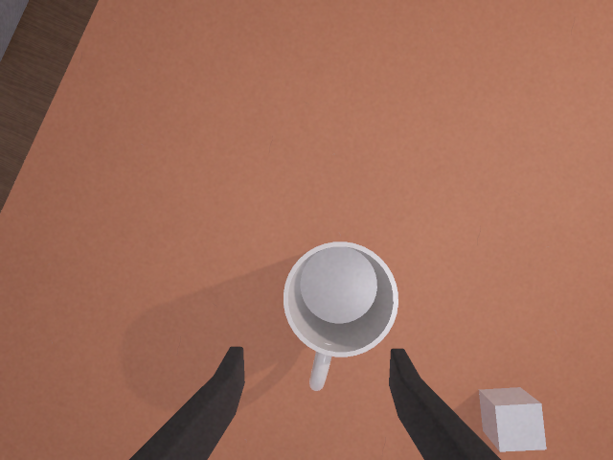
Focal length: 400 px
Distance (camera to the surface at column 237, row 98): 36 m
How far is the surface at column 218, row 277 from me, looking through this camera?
roughly 35.5cm
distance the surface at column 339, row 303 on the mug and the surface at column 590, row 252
roughly 21.6cm
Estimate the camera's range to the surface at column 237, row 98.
36 m can't be right. It looks like about 36cm.
